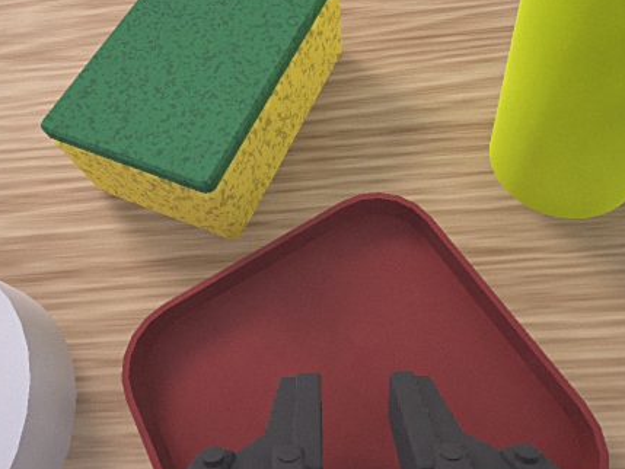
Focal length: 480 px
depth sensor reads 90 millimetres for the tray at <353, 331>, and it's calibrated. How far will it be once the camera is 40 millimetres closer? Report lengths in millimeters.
50 millimetres.
